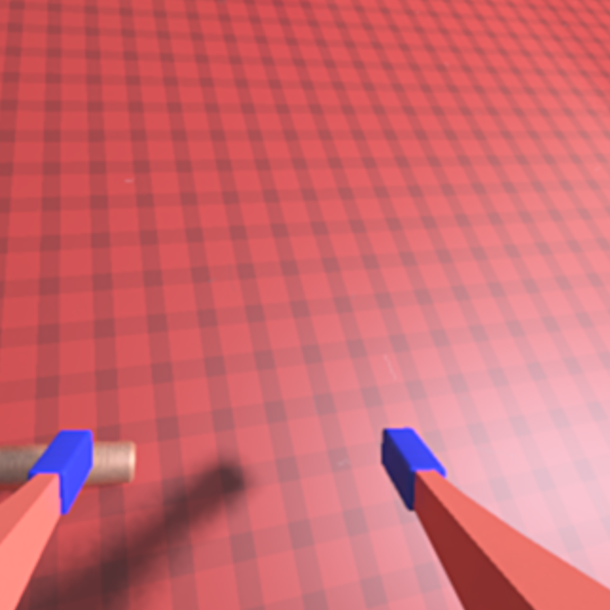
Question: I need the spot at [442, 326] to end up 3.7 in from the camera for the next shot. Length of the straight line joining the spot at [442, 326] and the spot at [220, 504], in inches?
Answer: approx. 3.7 in

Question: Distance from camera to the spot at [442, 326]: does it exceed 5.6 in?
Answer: yes

